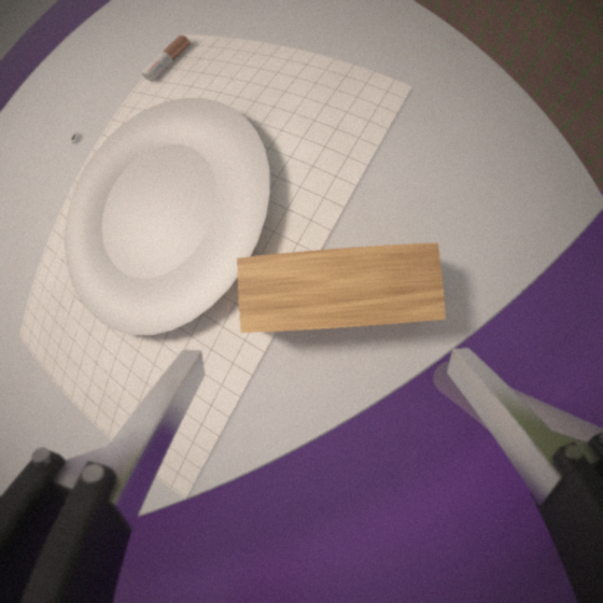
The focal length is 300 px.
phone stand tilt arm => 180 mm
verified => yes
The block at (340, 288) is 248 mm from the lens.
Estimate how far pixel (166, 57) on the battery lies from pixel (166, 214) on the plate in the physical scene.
I get 279 mm.
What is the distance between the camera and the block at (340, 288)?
According to the information above, 248 mm.
